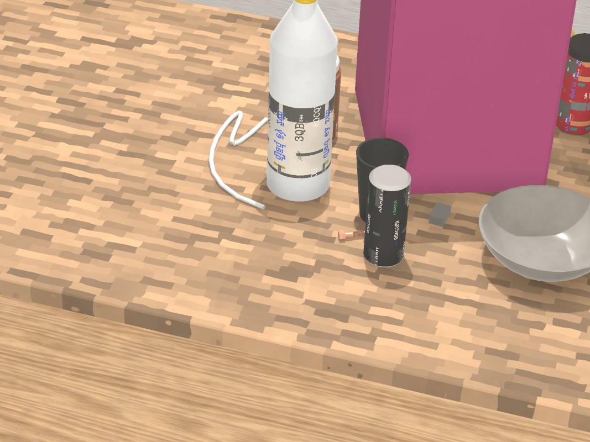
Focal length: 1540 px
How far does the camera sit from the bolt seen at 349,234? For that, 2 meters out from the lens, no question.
Relative to the camera, the bolt seen at 349,234 sits at a depth of 2 meters.
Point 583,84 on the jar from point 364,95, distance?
The distance from point 583,84 on the jar to point 364,95 is 0.3 meters.
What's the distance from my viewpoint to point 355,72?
The distance between the lens and point 355,72 is 2.3 meters.
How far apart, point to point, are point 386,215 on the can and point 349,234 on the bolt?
The direct distance between point 386,215 on the can and point 349,234 on the bolt works out to 0.1 meters.
